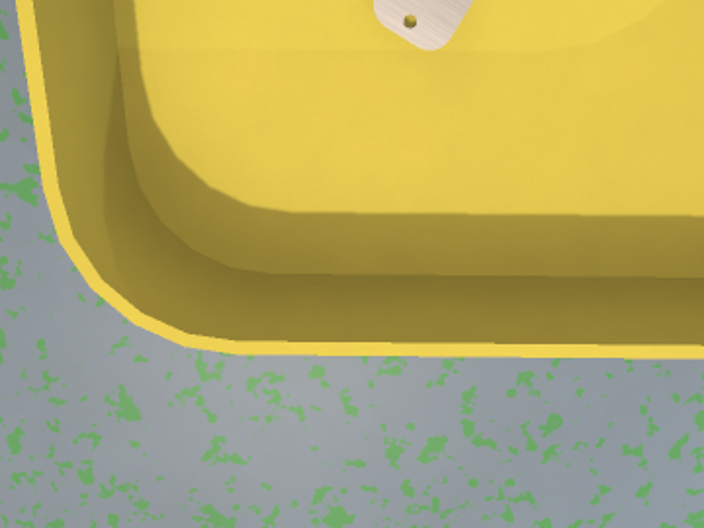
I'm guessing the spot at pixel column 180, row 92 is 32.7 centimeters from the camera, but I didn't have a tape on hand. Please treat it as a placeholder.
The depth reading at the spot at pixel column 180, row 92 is 23.8 centimeters.
